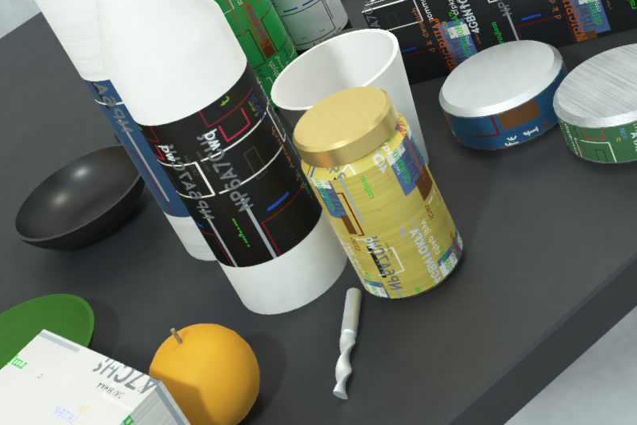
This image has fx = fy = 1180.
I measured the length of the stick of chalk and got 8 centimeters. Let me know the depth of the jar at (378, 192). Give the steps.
Actual span ≈ 12.5 cm
Edges: (329, 96), (427, 290)
Apparent span = √((427 − 329)² + (290 − 96)²) = 217 px
Distance = focal length × actual span ÷ apparent span = 1180 × 12.5 ÷ 217 = 68.0 cm
